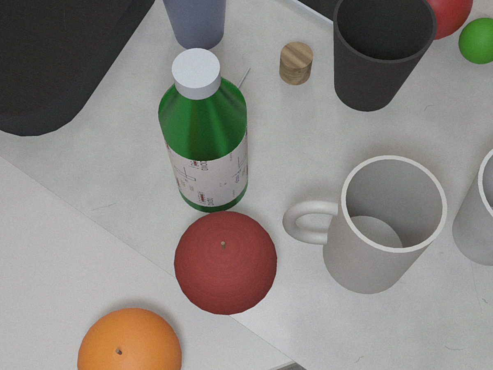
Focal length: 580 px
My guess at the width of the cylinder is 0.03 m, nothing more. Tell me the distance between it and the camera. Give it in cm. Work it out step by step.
Actual size ≈ 2.9 cm
Opposite edges: (279, 61), (311, 65)
Apparent size = √((311 - 279)² + (65 - 61)²) = 32 px
Distance = focal length · actual size / apparent size = 580 · 2.9 / 32 = 52.6 cm
